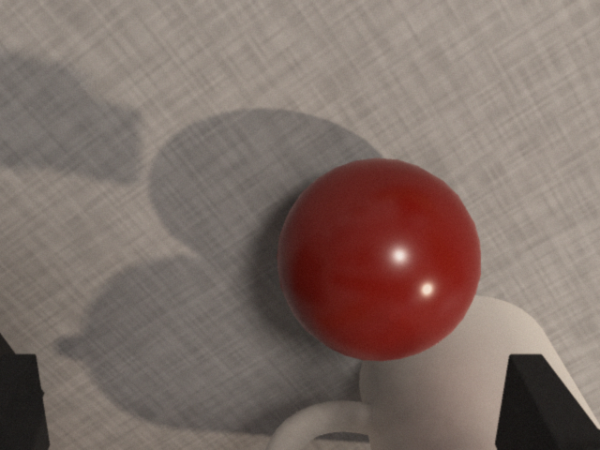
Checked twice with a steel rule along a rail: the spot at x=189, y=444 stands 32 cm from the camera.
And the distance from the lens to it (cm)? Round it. 32 cm
